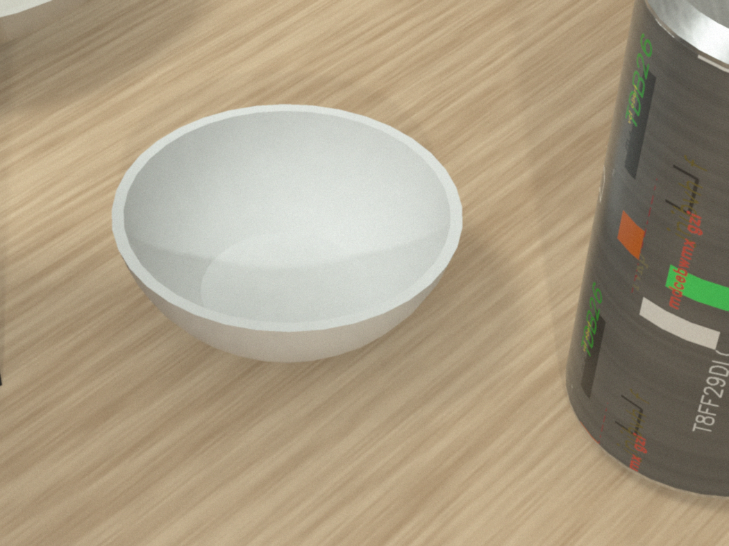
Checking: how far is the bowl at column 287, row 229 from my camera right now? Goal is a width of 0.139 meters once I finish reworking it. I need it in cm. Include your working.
True span ≈ 8.6 cm
Edge pixels: (113, 233), (460, 233)
Span in pixels = 460 - 113 = 347 px
Focal length ≈ 1510 px
Distance = focal length * true span / span in pixels = 1510 * 8.6 / 347 = 37.4 cm
